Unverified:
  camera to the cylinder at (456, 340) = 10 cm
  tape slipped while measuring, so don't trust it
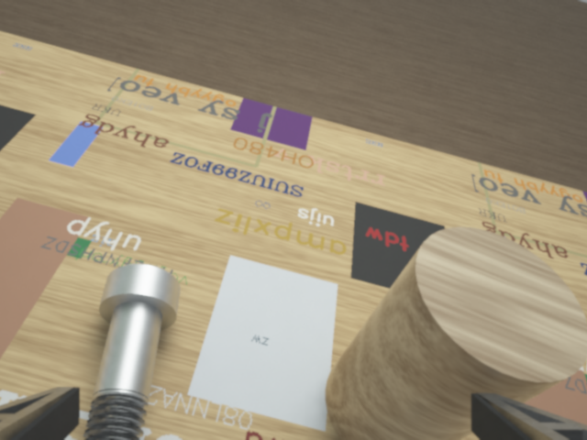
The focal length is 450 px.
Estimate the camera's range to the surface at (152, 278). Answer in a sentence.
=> Measured from the camera, the surface at (152, 278) is 17.3 cm away.
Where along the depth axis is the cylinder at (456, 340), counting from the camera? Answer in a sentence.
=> Along the camera's viewing axis, the cylinder at (456, 340) is 11.7 cm out.
